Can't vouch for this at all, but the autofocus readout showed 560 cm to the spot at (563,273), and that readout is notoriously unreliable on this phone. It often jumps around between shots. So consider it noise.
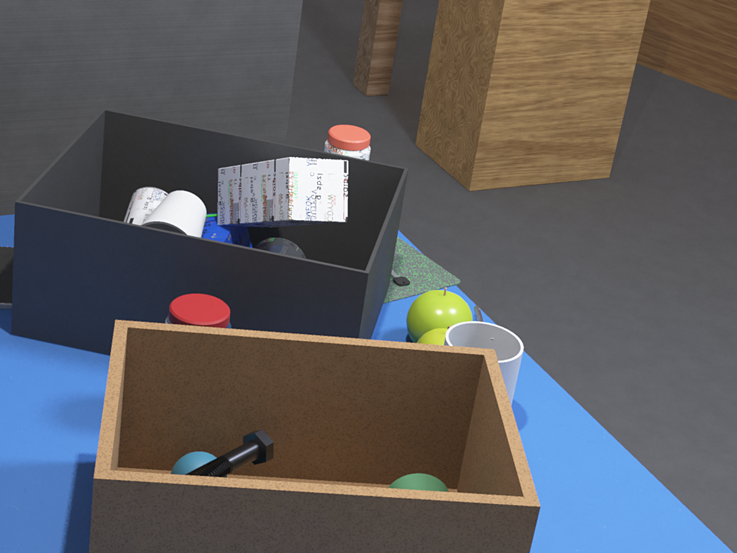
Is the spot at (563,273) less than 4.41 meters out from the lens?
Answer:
yes
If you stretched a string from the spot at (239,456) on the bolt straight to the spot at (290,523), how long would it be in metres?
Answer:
about 0.21 meters
